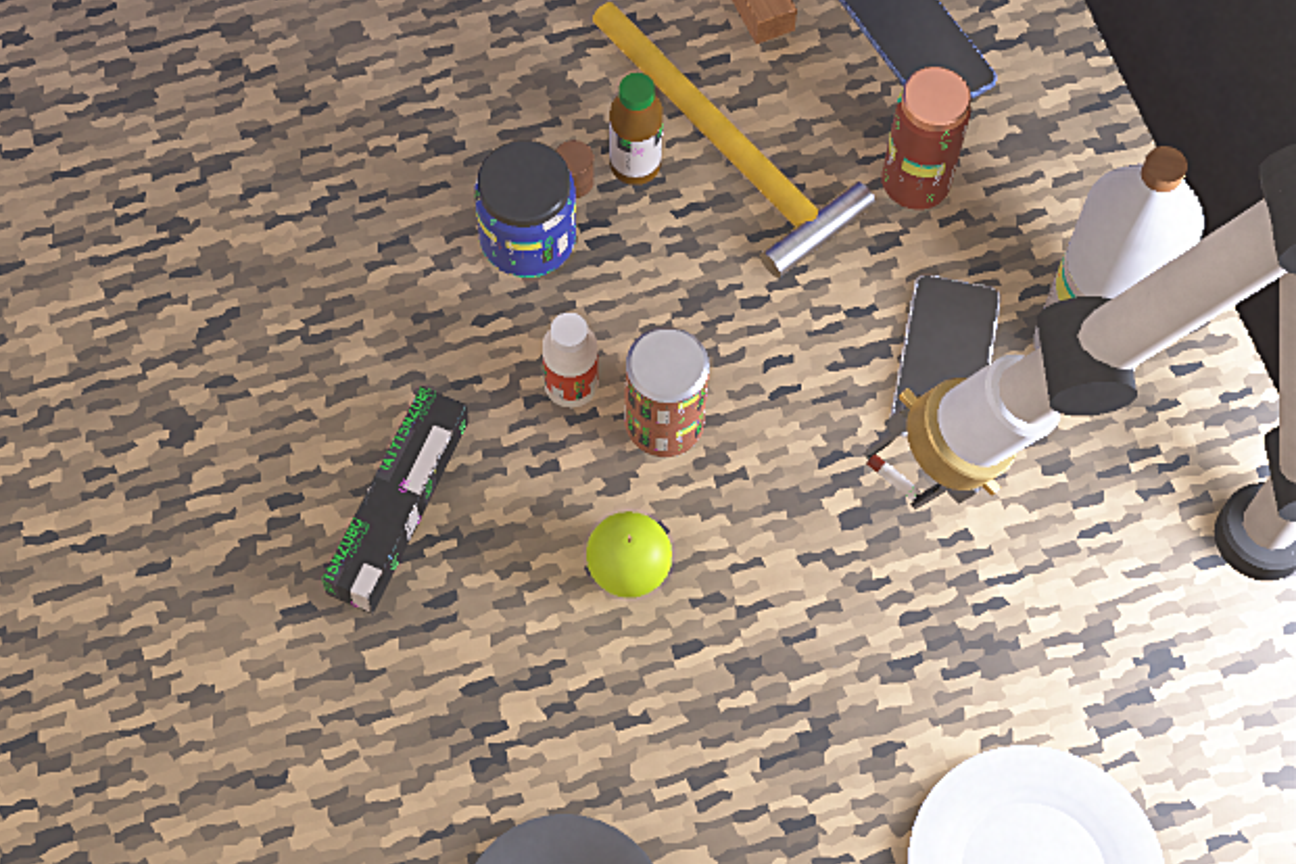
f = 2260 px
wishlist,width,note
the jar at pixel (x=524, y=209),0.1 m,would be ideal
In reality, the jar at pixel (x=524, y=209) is 0.08 m wide.
